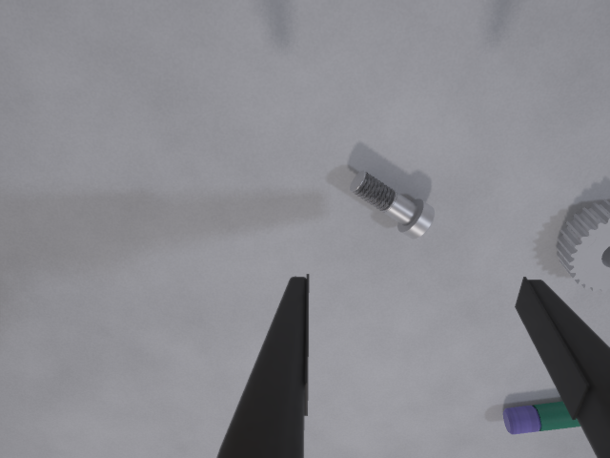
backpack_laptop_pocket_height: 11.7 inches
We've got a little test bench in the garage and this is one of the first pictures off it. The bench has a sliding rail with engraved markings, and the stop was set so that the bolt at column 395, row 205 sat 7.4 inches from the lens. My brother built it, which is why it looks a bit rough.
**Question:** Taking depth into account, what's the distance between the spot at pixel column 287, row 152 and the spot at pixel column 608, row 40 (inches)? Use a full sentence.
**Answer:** The distance from the spot at pixel column 287, row 152 to the spot at pixel column 608, row 40 is 4.5 inches.

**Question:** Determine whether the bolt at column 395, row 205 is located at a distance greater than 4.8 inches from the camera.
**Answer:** Yes.

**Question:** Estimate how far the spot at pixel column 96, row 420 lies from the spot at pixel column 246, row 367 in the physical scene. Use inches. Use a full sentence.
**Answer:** The direct distance between the spot at pixel column 246, row 367 and the spot at pixel column 96, row 420 works out to 3.4 inches.

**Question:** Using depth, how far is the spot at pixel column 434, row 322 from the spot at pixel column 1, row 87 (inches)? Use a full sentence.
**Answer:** The direct distance between the spot at pixel column 434, row 322 and the spot at pixel column 1, row 87 works out to 7.6 inches.

